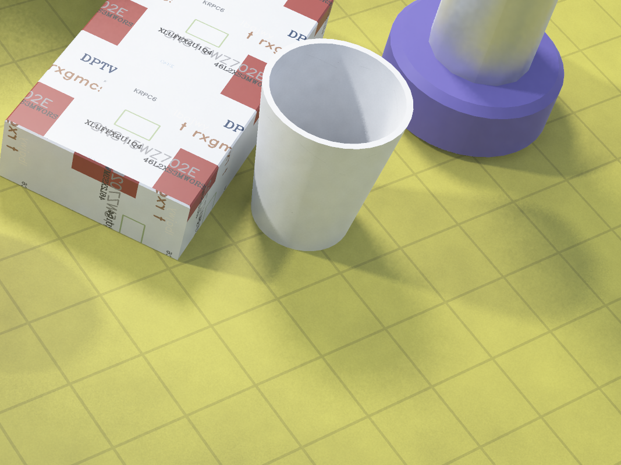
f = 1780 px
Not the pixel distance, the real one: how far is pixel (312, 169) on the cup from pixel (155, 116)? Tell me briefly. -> The Euclidean distance from pixel (312, 169) on the cup to pixel (155, 116) measures 83 millimeters.
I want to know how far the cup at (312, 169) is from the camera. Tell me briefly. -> The cup at (312, 169) sits 764 millimeters from the camera.
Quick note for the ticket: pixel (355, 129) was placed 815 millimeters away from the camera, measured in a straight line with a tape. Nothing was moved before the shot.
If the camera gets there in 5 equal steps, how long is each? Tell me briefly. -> That comes to 163 millimeters.
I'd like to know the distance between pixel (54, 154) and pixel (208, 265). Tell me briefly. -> From pixel (54, 154) to pixel (208, 265) it is 84 millimeters.
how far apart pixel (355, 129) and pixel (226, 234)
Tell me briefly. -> Measured in 3D, the distance from pixel (355, 129) to pixel (226, 234) is 76 millimeters.
